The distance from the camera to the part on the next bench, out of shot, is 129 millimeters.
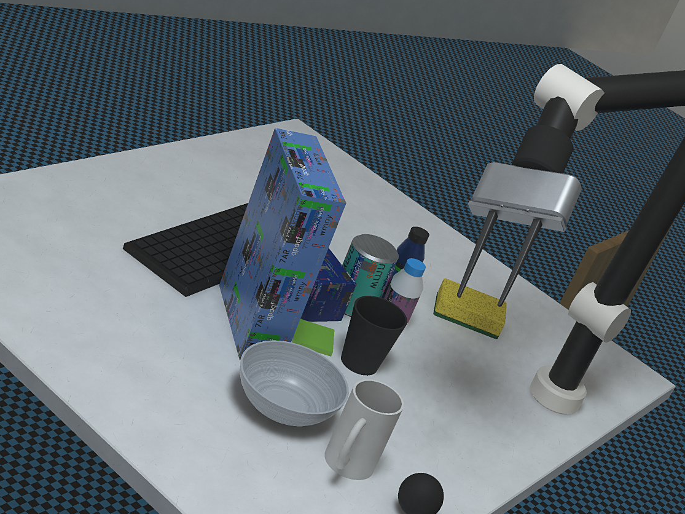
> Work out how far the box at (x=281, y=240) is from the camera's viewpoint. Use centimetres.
Looks like 166 cm.
